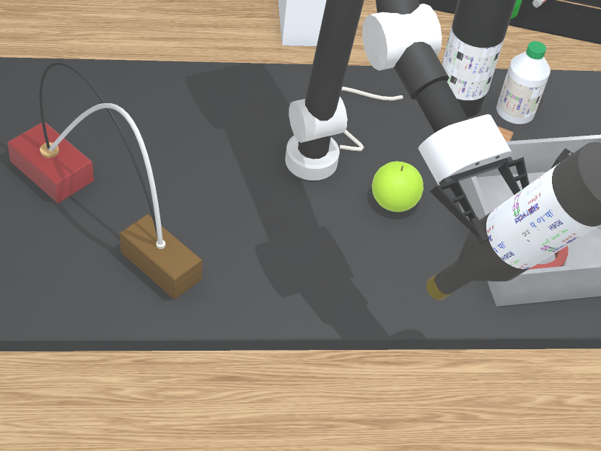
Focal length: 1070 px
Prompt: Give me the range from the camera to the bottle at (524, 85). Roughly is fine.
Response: approx. 1.8 m

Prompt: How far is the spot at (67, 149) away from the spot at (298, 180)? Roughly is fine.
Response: approx. 0.4 m

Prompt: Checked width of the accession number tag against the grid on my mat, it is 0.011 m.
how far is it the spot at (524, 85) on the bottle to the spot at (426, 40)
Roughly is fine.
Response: approx. 0.6 m

